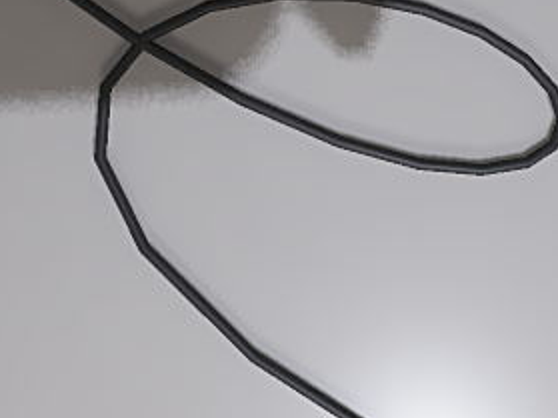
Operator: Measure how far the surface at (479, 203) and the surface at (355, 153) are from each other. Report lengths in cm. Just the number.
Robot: 4.1
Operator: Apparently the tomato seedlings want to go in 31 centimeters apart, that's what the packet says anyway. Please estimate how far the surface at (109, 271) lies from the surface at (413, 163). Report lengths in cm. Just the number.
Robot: 9.5
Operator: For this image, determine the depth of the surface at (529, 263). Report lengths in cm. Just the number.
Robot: 26.8
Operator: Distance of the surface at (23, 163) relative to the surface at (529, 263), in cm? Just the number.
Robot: 15.4
